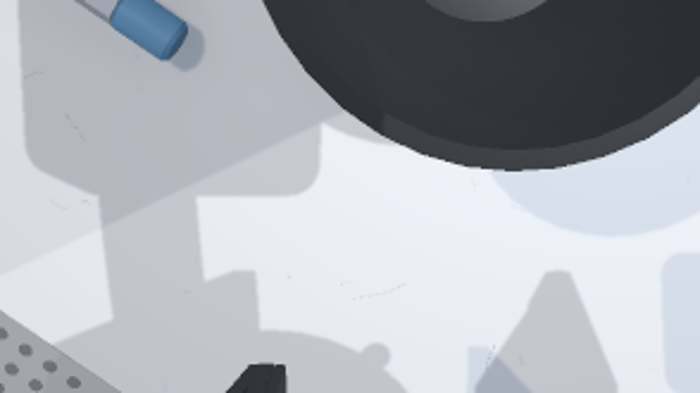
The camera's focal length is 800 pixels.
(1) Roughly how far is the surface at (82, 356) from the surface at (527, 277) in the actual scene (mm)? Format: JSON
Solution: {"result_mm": 123}
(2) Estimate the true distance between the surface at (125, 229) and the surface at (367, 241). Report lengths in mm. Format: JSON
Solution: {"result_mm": 63}
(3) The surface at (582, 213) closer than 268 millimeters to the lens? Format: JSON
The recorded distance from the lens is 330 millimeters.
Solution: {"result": false}
